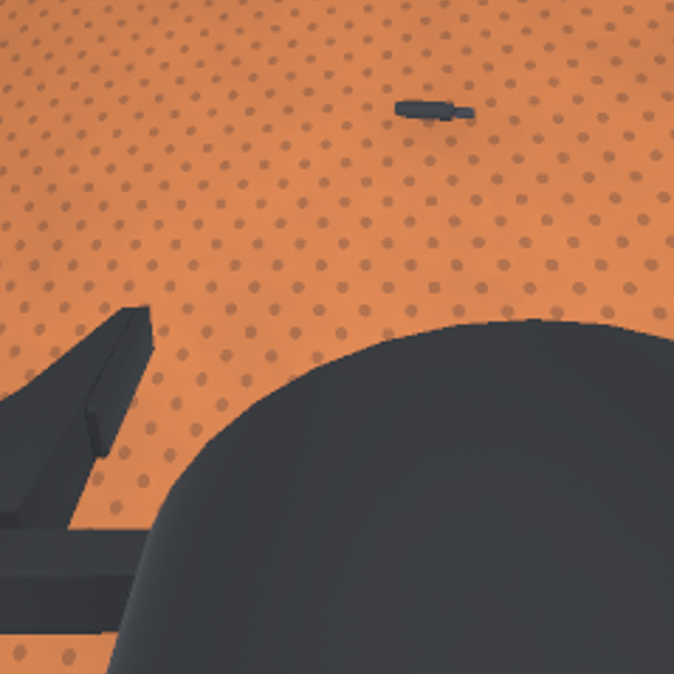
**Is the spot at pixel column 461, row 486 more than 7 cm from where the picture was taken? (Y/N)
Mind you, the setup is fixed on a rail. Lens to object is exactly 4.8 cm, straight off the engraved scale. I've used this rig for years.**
N

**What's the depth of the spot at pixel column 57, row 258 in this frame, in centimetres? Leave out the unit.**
33.6

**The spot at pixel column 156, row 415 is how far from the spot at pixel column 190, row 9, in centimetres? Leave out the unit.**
25

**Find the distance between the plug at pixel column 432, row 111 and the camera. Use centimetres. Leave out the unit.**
30.8

